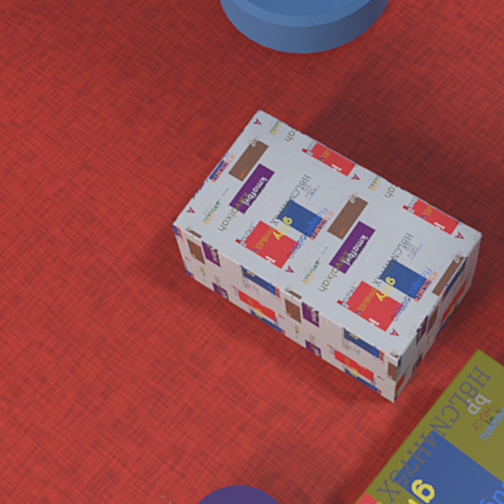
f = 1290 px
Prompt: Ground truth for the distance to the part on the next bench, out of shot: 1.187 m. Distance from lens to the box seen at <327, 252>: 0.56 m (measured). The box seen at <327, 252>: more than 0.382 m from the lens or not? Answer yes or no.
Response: yes

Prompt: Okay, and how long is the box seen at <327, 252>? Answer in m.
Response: 0.126 m

